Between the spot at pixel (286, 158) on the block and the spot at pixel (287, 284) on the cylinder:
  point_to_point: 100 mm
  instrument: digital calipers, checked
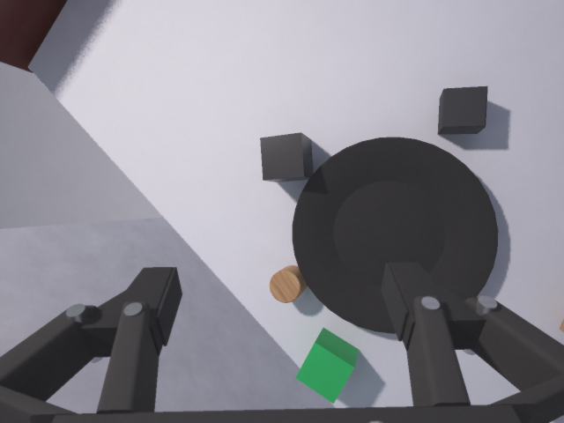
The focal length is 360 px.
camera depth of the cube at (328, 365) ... 270 mm
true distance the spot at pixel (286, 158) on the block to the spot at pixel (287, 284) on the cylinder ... 100 mm
